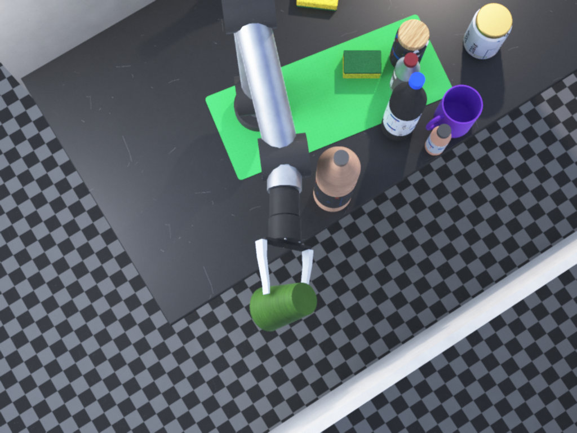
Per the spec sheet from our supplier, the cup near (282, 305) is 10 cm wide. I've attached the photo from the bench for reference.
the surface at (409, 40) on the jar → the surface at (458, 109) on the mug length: 29 cm
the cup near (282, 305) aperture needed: 10 cm
